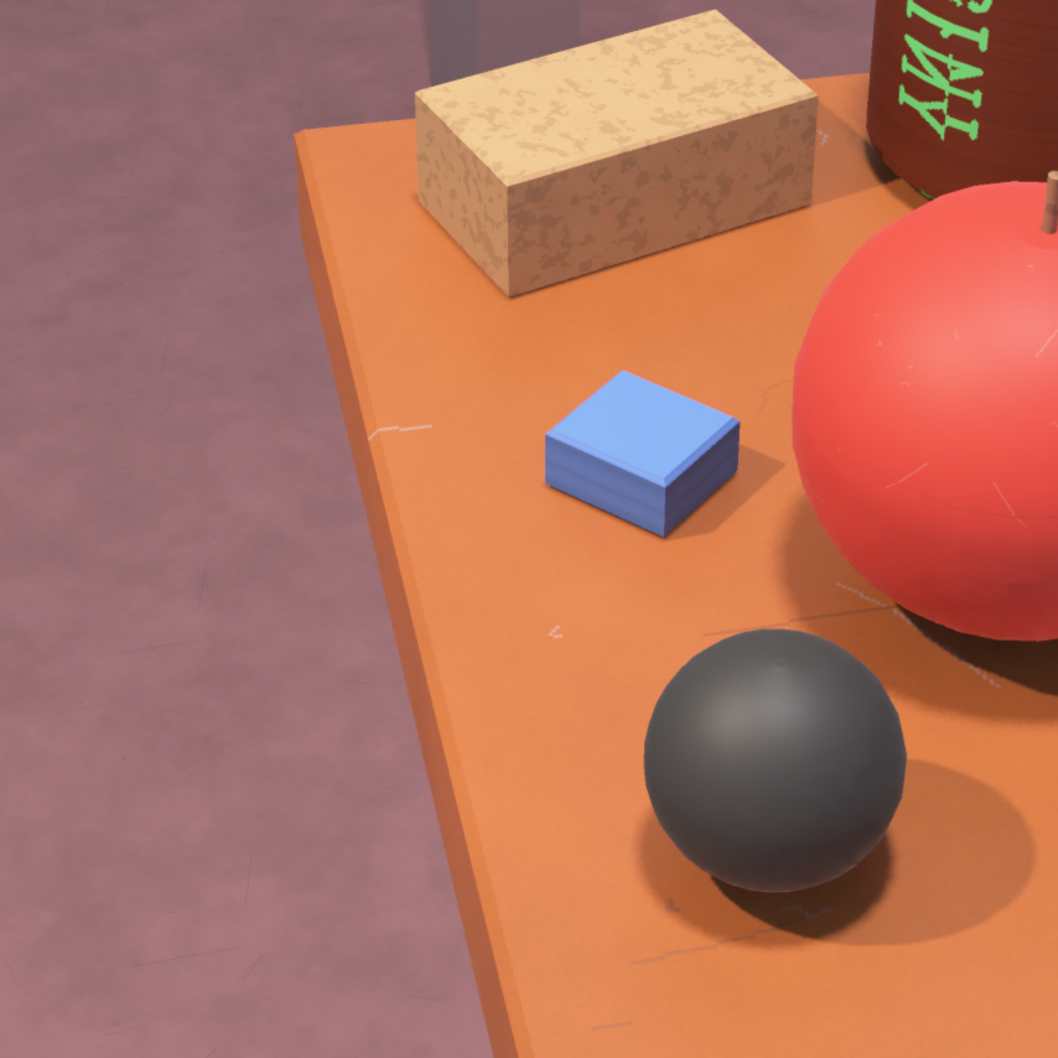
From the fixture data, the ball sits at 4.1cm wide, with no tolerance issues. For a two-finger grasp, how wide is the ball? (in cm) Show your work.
Real size ≈ 4.1 cm (as stated)
No estimate is needed, so the answer is 4.1 cm.
